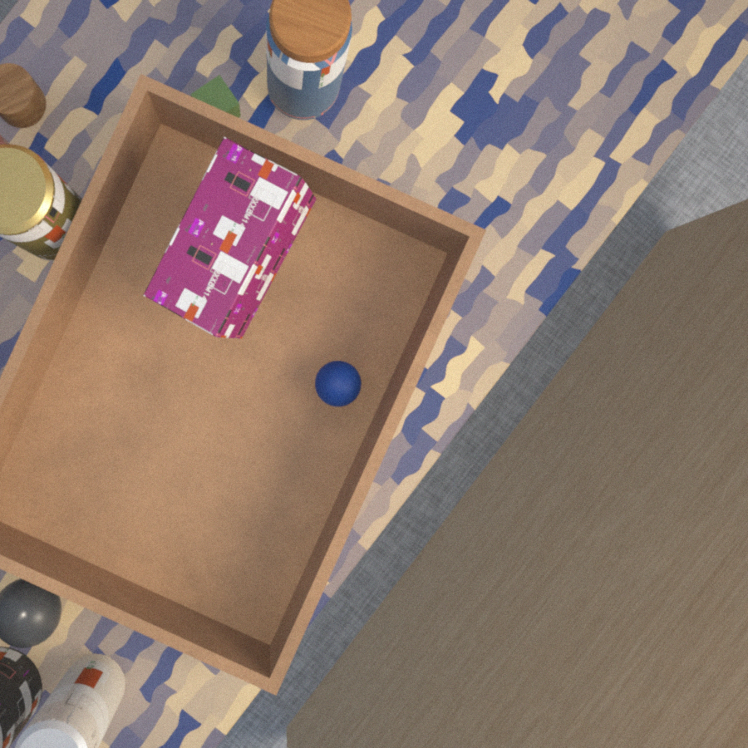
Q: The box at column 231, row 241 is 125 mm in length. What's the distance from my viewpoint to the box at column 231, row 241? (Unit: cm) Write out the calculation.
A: Physical size = 12.5 cm (from the question)
Edge pixels: (190, 321), (273, 162)
Size in the image = sqrt((273 - 190)^2 + (321 - 162)^2) = 179 px
Focal length ≈ 720 px
Depth = focal length * physical size / size in the image = 720 * 12.5 / 179 = 50.3 cm
